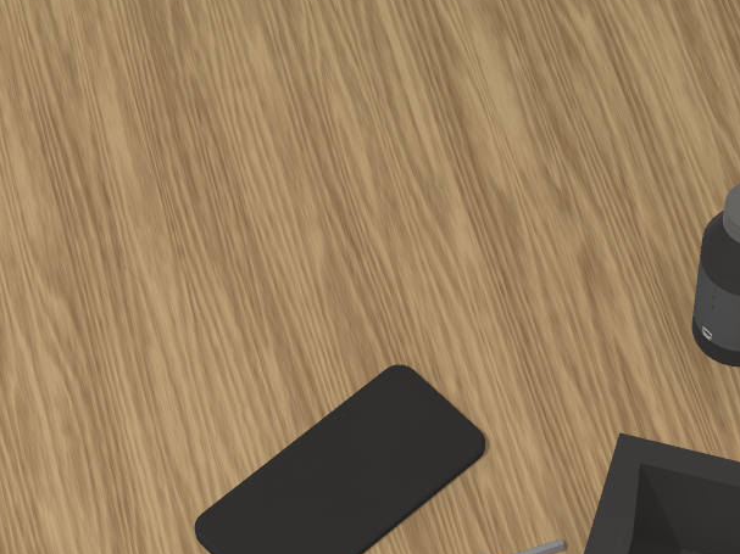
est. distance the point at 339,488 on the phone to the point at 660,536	16 cm
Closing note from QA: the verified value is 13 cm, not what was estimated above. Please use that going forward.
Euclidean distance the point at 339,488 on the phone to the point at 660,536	13 cm
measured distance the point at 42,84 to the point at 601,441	30 cm
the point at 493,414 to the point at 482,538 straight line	6 cm
